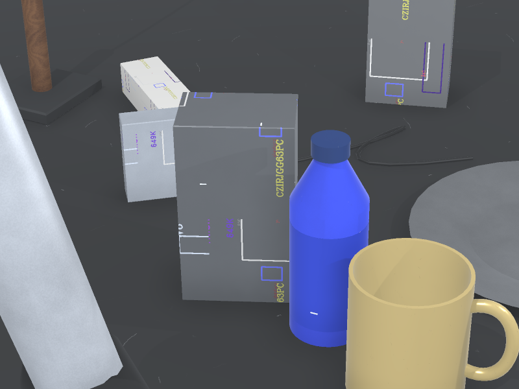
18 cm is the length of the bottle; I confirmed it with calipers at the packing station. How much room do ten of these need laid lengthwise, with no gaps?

It works out to 180 cm.

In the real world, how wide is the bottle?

6.1 cm wide.

